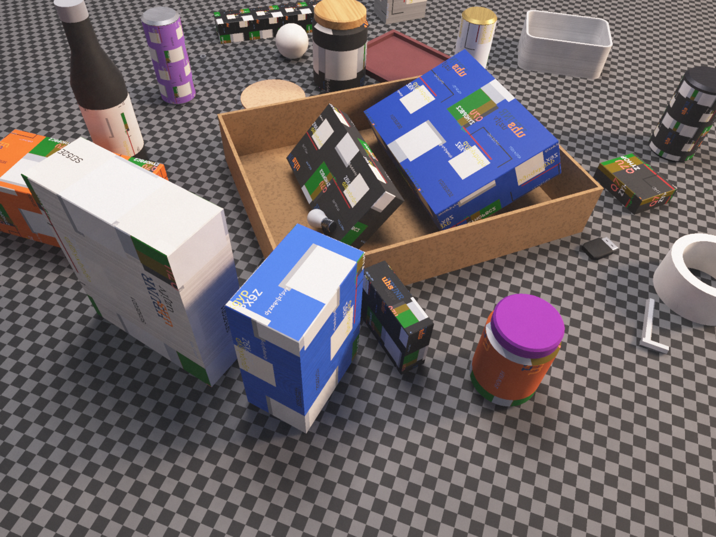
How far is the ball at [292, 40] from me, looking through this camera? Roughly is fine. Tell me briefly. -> Depth: 93 cm.
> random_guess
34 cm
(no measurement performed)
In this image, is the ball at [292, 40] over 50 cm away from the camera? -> yes
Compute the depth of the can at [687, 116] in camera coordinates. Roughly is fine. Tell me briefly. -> 77 cm from the camera.
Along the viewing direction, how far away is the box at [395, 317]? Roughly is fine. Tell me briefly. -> About 53 cm from the camera.
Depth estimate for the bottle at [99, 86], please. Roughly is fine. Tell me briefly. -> 64 cm.
